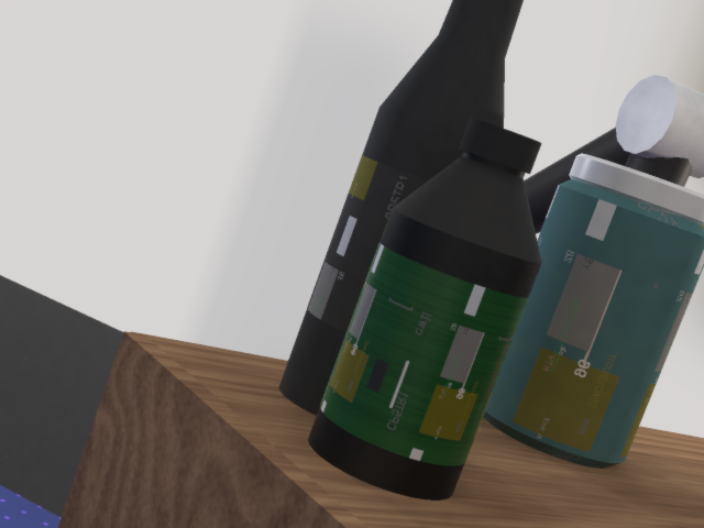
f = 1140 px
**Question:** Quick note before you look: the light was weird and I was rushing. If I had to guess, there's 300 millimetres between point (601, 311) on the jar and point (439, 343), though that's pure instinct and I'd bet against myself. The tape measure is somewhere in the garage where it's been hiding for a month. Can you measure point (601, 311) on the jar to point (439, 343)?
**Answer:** 177 millimetres

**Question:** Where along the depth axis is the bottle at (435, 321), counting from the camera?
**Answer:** 431 millimetres

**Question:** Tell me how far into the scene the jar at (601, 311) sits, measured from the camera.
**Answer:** 581 millimetres

